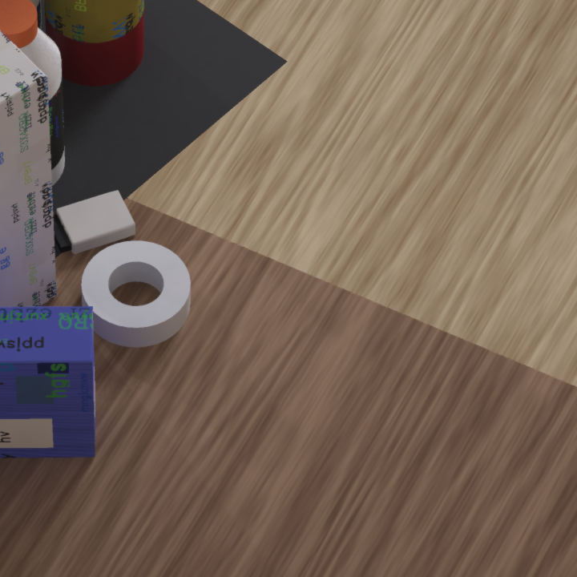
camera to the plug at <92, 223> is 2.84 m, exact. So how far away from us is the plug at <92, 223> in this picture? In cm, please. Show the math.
Depth = 284.0 cm (as stated)
Answer: 284.0 cm
